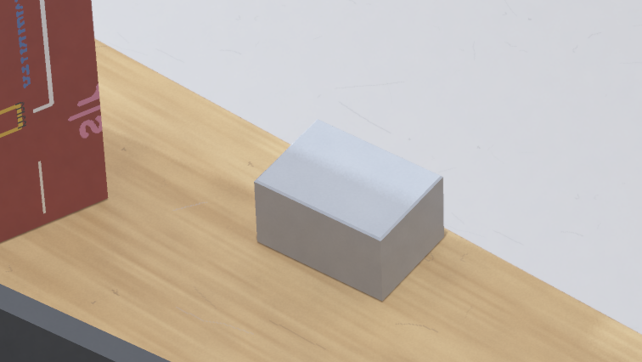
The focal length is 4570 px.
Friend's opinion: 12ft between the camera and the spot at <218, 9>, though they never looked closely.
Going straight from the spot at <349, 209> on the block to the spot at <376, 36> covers 5ft.
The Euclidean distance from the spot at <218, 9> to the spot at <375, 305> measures 5ft.
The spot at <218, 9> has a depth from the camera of 10ft.
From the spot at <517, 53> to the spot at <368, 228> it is 5ft.
